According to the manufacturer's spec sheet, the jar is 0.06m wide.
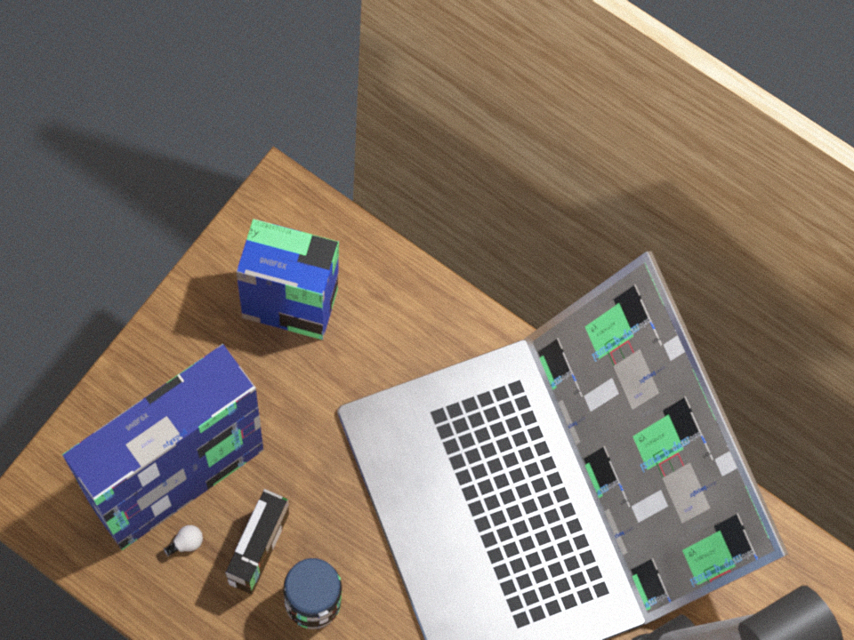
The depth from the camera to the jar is 1.95m.
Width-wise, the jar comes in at 0.06m.
